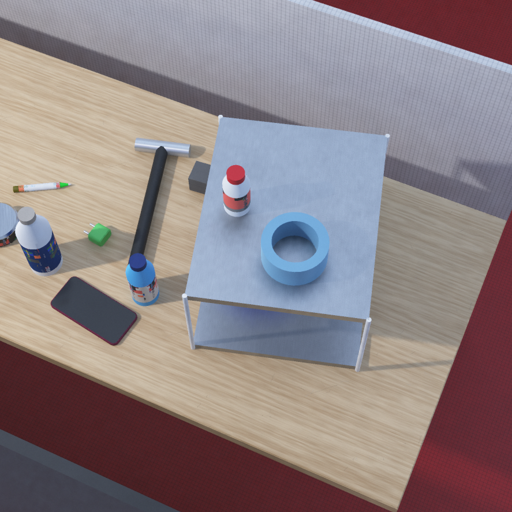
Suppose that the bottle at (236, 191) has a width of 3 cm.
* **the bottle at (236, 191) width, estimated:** 3 cm
